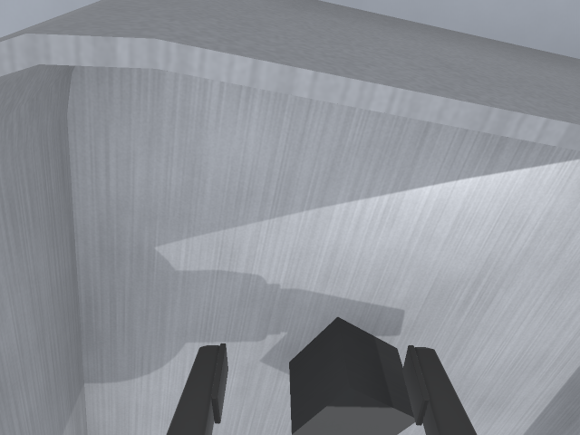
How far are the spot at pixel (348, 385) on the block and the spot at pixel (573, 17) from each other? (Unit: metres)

0.119

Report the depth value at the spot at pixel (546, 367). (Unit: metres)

0.181

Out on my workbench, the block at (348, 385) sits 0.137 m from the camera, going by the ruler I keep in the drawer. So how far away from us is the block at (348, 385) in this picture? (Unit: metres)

0.137

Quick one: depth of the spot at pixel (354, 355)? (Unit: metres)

0.15

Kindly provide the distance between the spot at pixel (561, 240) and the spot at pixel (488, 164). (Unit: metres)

0.042

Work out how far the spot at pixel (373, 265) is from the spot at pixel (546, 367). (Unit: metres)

0.094

